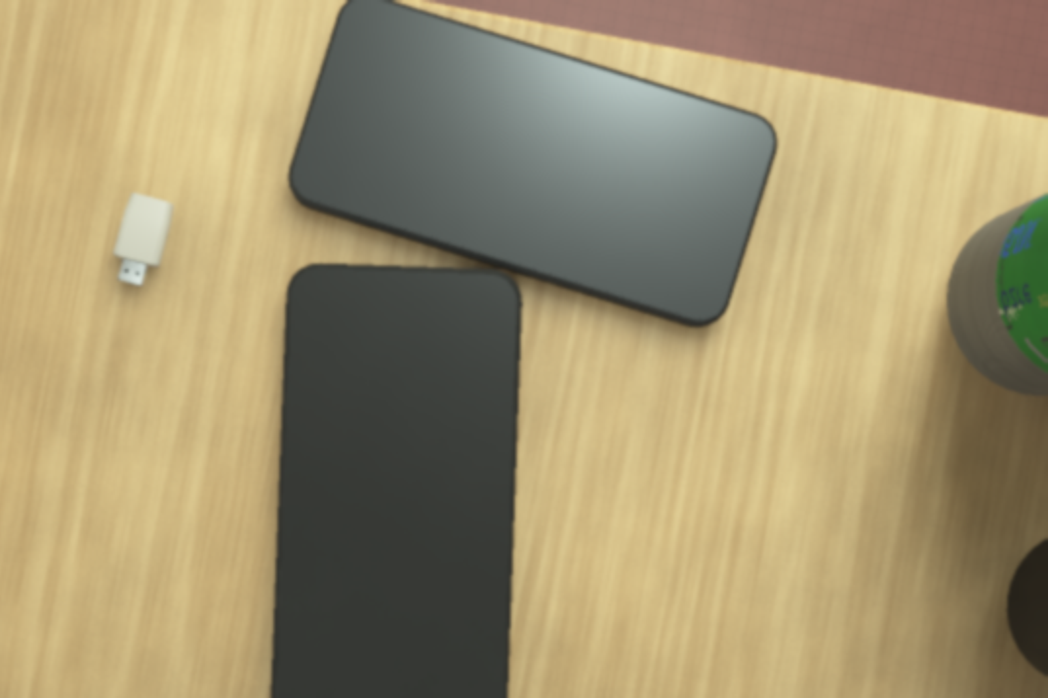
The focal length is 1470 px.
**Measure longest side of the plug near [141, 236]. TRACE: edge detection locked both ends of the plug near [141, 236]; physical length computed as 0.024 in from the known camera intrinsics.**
Roughly 1 in. The 0.024 in figure must have the wrong number or unit.

